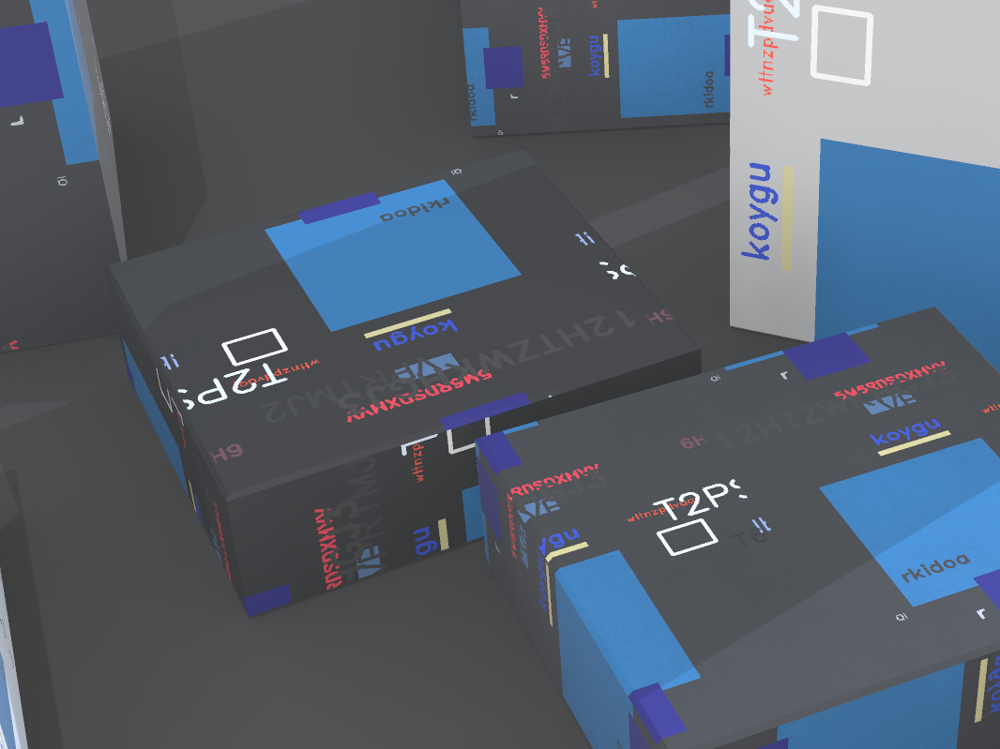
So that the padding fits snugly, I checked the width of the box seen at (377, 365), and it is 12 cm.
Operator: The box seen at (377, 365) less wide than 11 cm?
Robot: no
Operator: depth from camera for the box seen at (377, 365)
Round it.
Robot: 47 cm
